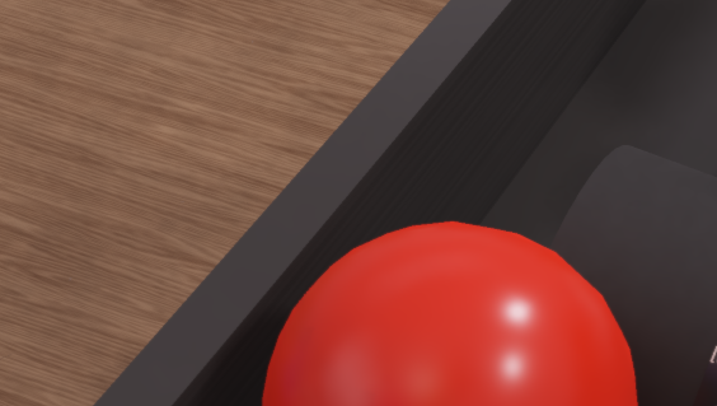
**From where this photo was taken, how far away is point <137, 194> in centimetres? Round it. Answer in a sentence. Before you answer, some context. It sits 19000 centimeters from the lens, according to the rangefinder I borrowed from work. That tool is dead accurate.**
About 153 centimeters, going by the photo. Is 19000 centimeters a typo?

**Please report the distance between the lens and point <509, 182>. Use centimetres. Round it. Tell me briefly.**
48 centimeters or so.

